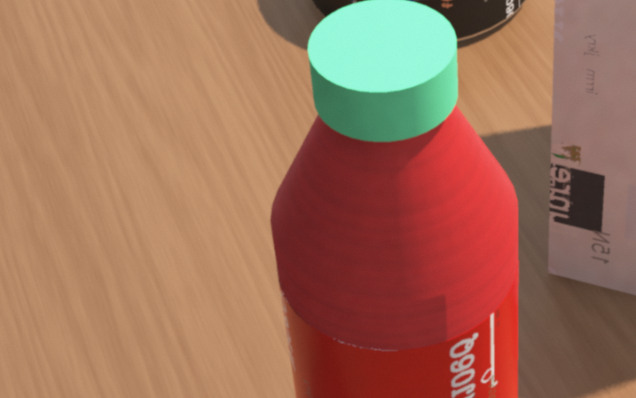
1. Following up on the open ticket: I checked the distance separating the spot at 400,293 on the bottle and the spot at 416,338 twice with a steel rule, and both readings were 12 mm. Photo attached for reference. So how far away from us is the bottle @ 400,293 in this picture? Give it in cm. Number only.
28
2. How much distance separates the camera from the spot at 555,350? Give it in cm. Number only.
38.8
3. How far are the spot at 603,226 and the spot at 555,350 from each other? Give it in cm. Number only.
3.3
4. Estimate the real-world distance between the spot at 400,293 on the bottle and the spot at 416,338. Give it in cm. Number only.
1.2
